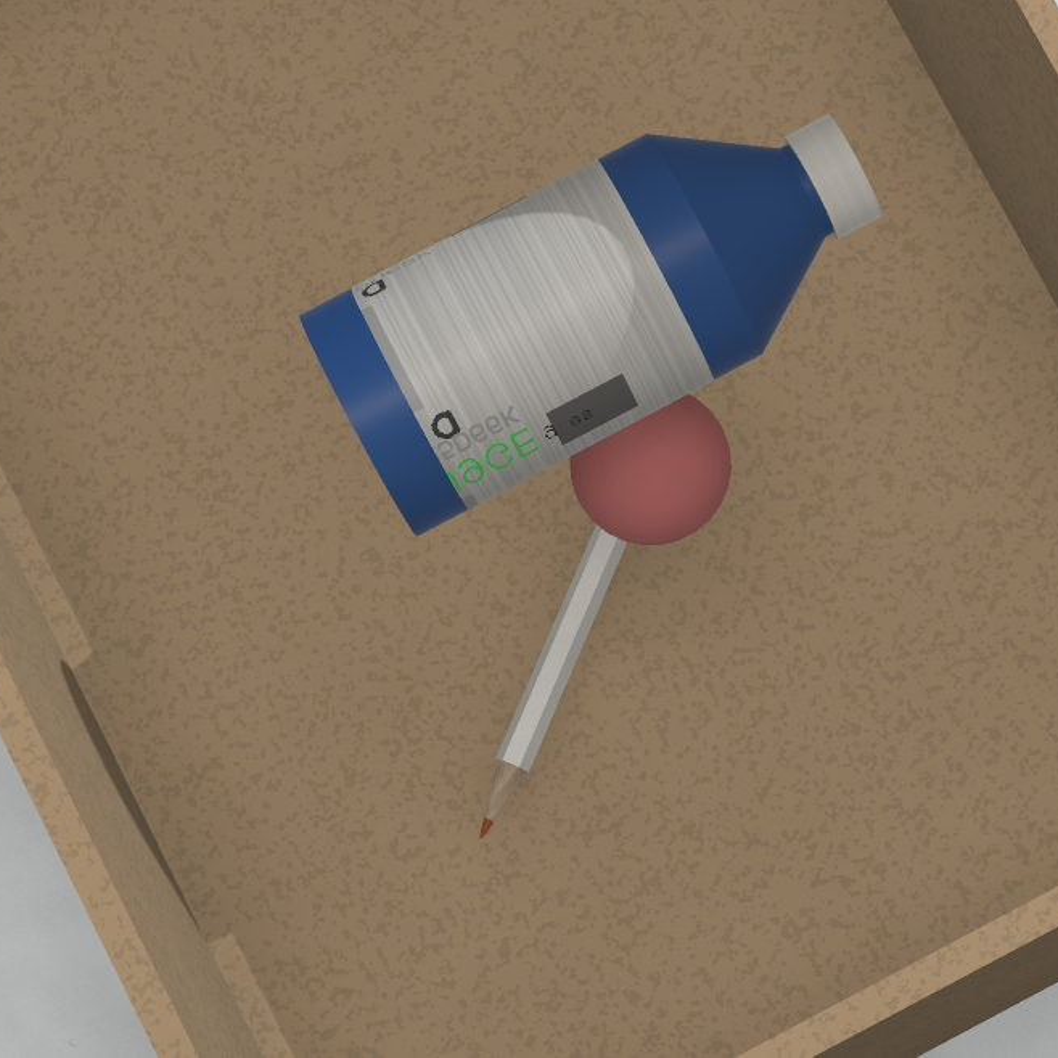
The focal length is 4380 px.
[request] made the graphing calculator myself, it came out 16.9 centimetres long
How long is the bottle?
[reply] Approximately 14.6 centimetres.
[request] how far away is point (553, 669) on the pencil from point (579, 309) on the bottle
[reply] Approximately 12 centimetres.
